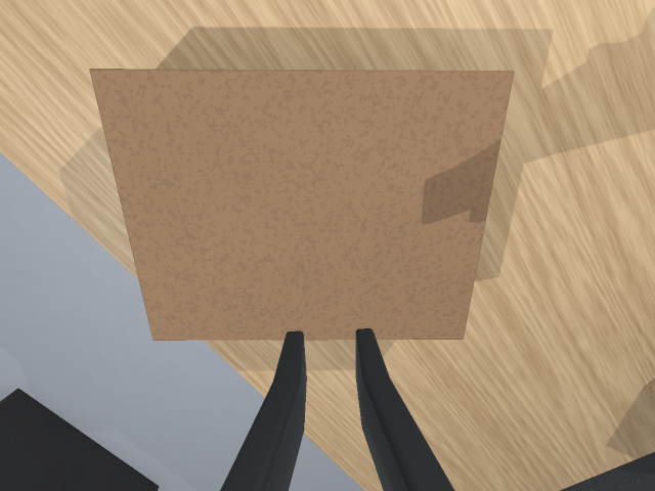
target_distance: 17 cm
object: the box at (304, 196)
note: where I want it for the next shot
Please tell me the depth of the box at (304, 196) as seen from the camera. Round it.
Roughly 20 cm
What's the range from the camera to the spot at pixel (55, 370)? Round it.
Roughly 149 cm
